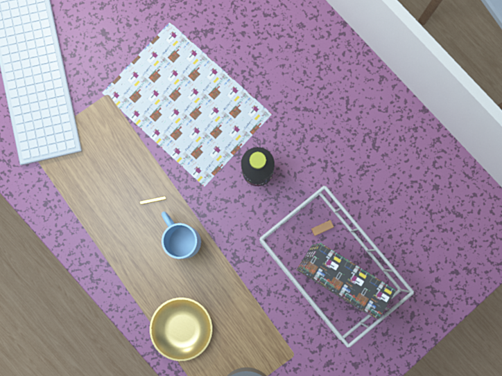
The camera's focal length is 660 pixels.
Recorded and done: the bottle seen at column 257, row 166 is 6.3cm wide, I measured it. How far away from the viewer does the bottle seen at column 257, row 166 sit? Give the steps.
Physical size = 6.3 cm (given)
Edges: (241, 166), (274, 166)
Size in the image = 274 - 241 = 33 px
Depth = focal length × physical size / size in the image = 660 × 6.3 / 33 = 126.0 cm
